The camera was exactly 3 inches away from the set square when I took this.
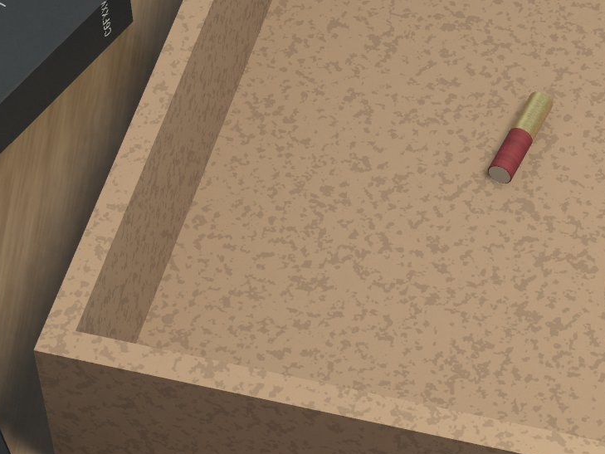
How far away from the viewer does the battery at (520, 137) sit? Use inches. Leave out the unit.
41
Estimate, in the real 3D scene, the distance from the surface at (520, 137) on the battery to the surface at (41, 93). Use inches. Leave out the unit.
8
